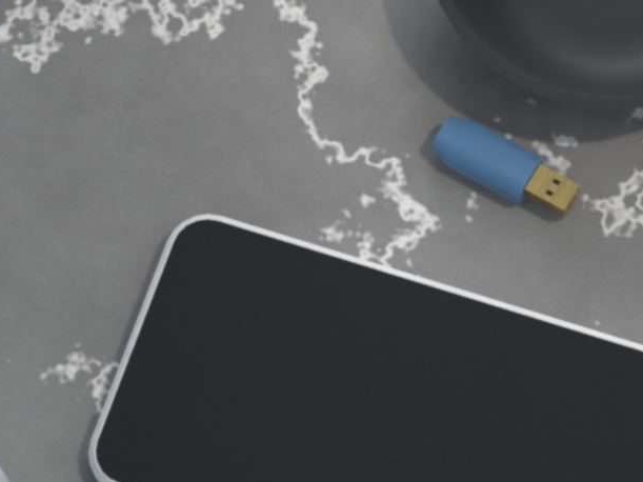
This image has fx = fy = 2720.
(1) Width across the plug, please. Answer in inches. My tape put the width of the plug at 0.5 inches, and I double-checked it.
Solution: The answer is 0.5 inches.
